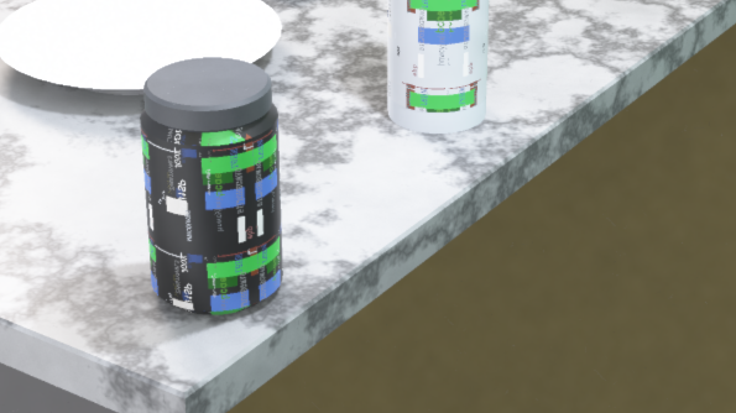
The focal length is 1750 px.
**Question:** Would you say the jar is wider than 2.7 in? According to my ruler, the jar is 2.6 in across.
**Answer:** nope

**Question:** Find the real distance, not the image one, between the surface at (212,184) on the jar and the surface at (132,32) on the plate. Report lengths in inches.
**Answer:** ~15.1 in

